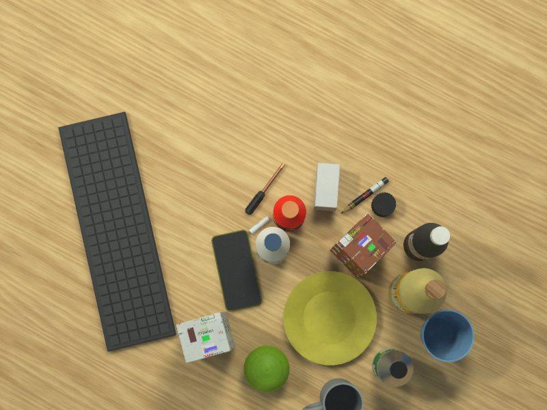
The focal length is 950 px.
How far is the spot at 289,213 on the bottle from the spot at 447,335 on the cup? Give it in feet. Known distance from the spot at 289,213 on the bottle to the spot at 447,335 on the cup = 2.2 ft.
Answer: 2.2 ft
